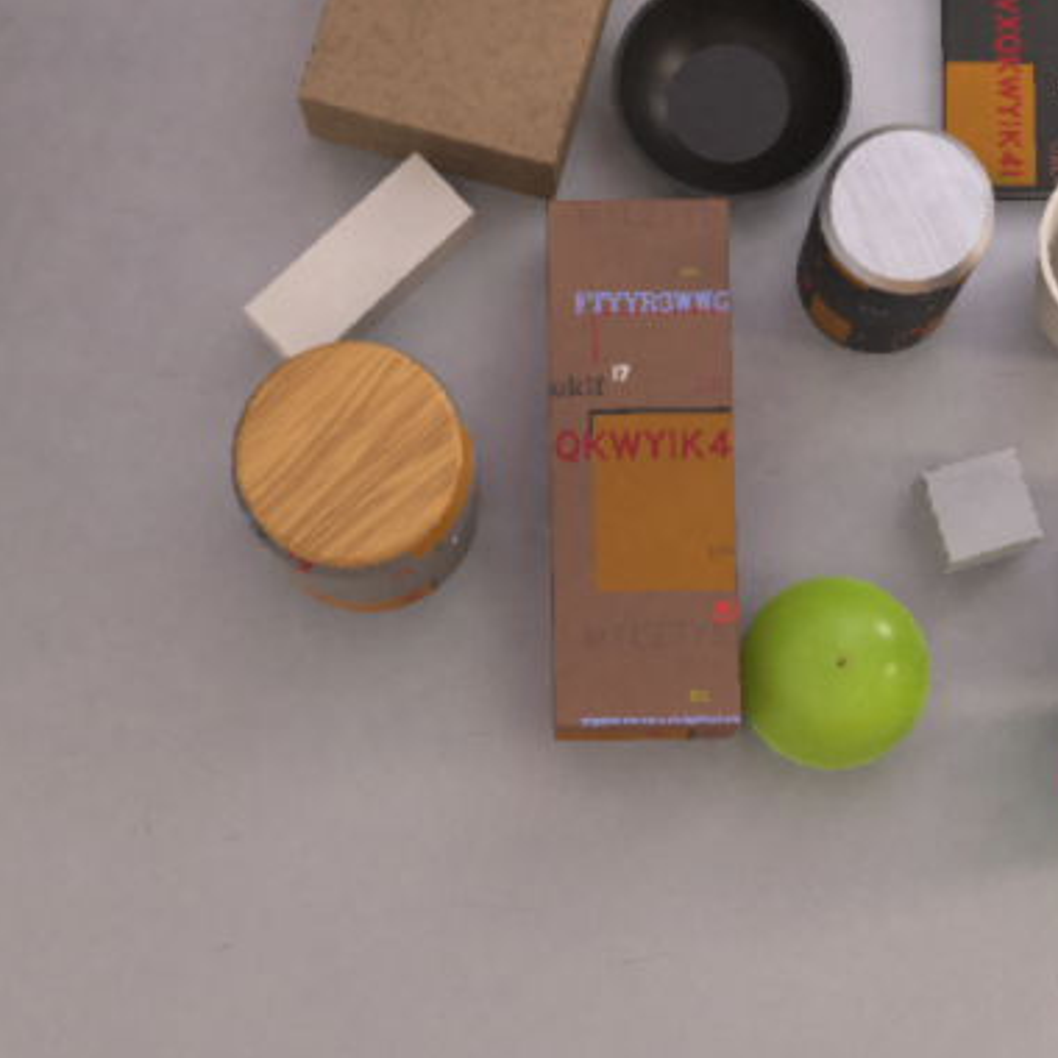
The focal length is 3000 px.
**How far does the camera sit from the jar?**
1.094 m

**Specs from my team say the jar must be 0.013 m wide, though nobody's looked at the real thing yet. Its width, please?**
0.089 m

